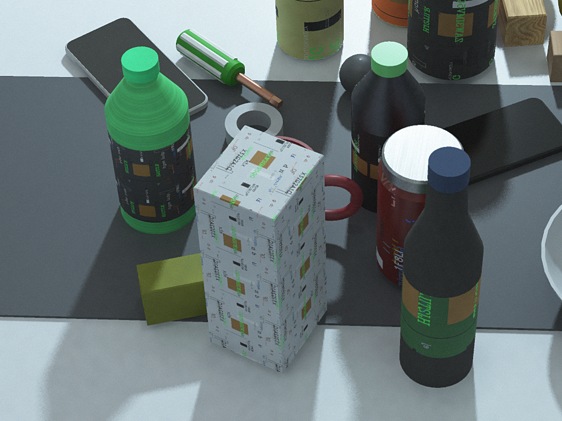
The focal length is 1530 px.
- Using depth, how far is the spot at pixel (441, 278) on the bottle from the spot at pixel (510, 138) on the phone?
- Roughly 12.2 in.
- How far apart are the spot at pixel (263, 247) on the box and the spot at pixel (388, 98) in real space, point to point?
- They're about 8.1 in apart.
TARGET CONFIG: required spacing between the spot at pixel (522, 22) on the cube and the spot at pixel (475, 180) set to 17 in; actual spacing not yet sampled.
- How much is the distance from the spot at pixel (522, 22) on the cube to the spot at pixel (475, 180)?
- Roughly 7.7 in.
